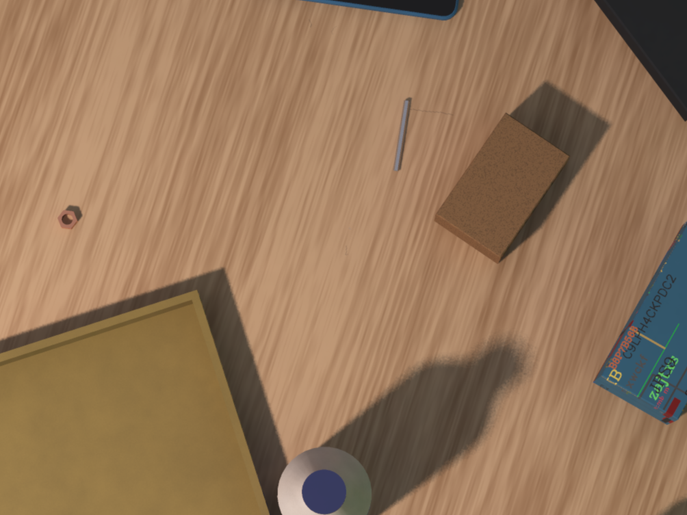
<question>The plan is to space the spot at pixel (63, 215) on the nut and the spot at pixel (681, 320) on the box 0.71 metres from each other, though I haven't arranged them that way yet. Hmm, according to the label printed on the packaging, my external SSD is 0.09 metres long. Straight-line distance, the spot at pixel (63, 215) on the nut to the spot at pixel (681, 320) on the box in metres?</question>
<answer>0.46</answer>
